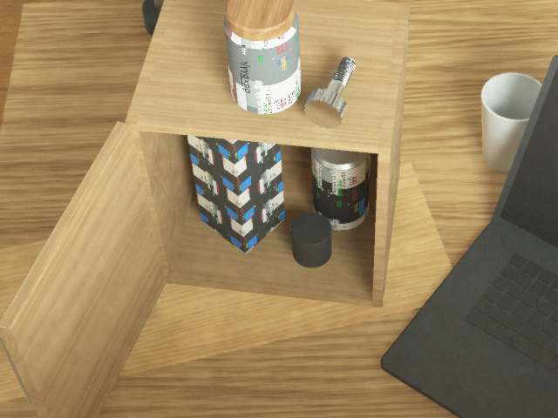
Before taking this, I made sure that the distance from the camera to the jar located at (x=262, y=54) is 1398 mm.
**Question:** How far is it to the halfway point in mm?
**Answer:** It works out to 699 mm.

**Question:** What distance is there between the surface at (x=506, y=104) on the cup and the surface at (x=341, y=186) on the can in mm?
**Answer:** It comes to 354 mm.

